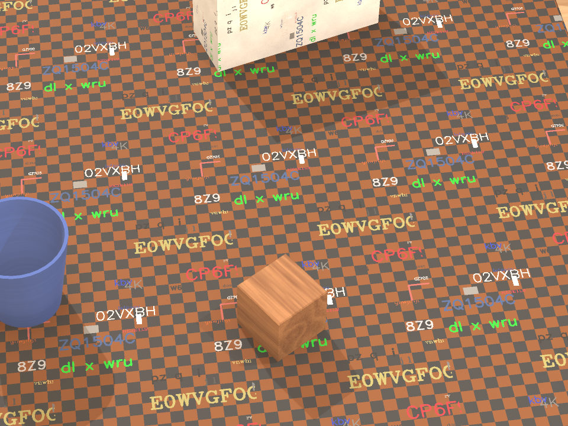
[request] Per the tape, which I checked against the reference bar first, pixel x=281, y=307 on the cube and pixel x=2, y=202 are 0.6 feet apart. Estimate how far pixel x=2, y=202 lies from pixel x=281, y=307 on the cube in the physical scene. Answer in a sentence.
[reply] The answer is 0.6 feet.
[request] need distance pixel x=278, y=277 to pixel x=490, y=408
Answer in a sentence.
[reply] I get 0.5 feet.
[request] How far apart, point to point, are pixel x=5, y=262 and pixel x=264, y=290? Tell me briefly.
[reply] 0.6 feet
